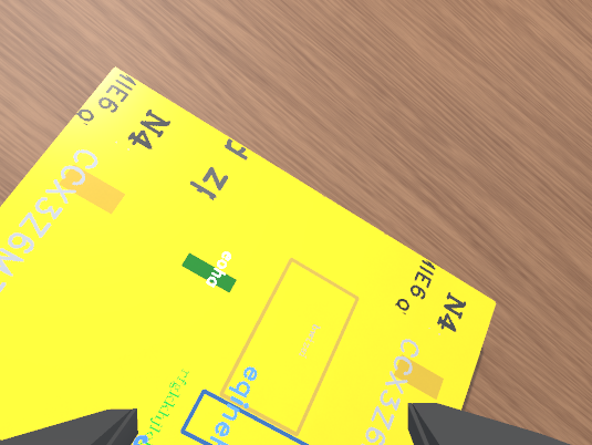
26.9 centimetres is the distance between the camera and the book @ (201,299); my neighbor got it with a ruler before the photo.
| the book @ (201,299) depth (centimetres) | 26.9 |
